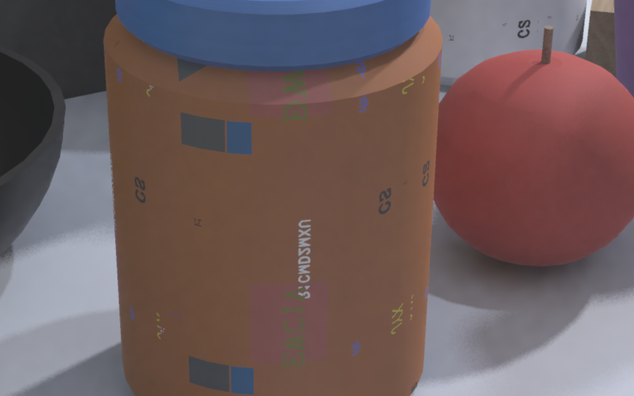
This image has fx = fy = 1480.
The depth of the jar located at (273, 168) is 0.302 meters.
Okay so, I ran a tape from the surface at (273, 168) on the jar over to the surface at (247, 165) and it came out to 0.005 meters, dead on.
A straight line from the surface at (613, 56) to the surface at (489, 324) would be 0.165 meters long.
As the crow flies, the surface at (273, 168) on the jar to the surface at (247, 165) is 0.005 meters.
